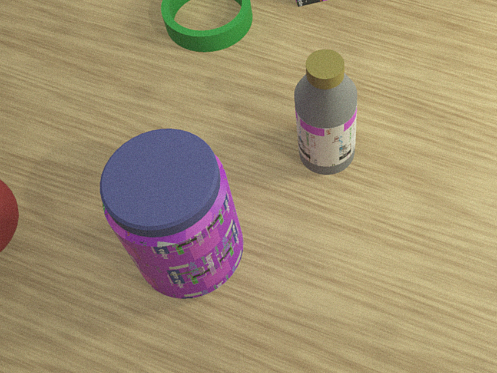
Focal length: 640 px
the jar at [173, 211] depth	42.2cm
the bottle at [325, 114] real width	5cm
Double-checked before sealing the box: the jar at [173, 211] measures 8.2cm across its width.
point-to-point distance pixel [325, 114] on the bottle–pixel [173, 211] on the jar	14.7cm
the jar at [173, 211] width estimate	8.2cm
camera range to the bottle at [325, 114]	50.9cm
